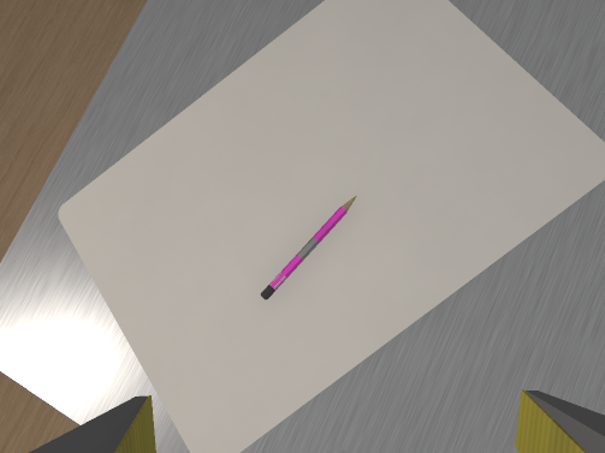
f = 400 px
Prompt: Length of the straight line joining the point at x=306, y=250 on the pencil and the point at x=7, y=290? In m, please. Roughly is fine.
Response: 0.3

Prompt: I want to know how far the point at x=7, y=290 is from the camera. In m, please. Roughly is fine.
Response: 0.39

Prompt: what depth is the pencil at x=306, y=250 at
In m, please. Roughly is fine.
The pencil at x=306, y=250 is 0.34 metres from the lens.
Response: 0.34

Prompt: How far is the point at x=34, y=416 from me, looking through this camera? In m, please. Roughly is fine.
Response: 1.07

